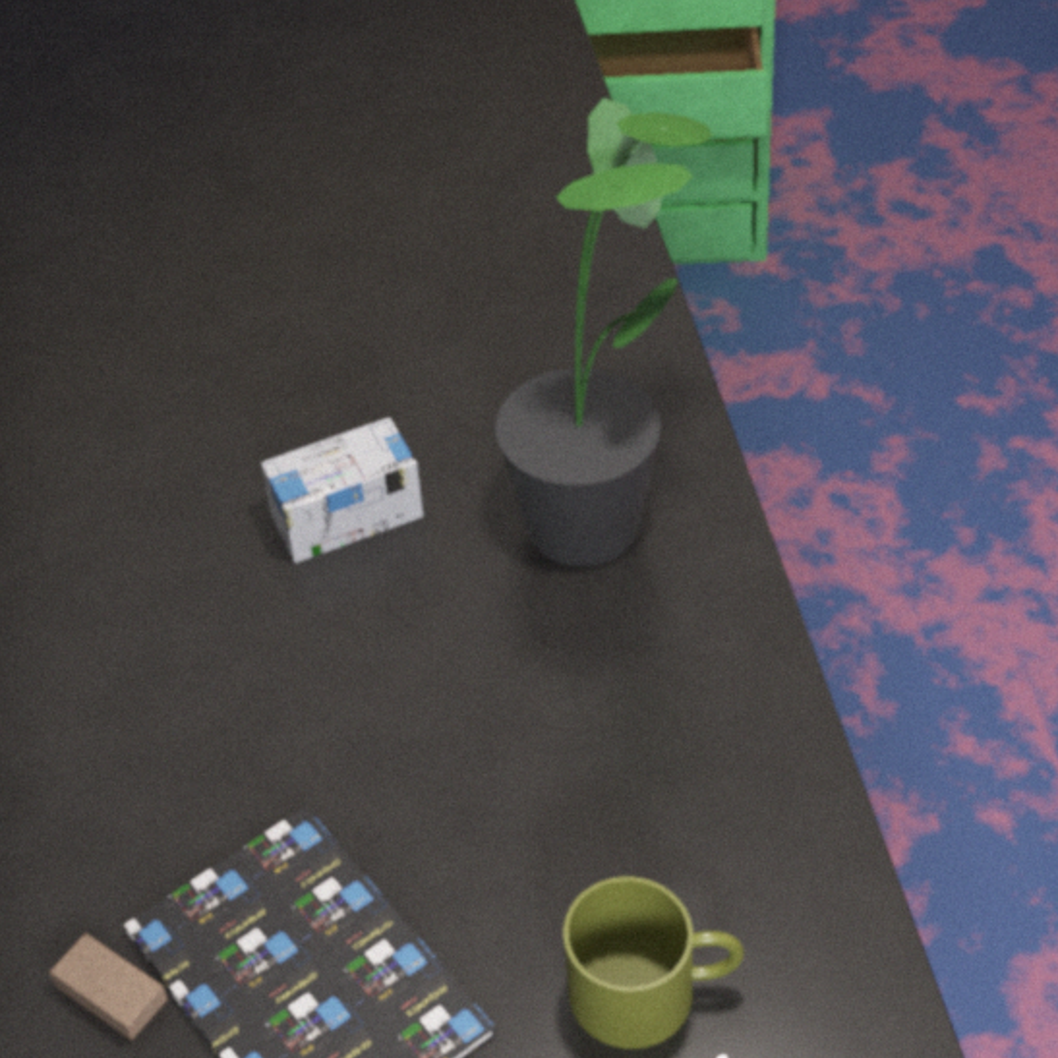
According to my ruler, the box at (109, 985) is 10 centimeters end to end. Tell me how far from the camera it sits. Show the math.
Actual size: about 10.0 cm (given)
Opposite edges: (67, 956), (152, 1016)
Size in pixels = sqrt((152 - 67)^2 + (1016 - 956)^2) = 104 px
Focal length: about 2130 px
Depth = focal length * actual size / size in pixels = 2130 * 10.0 / 104 = 204.8 cm
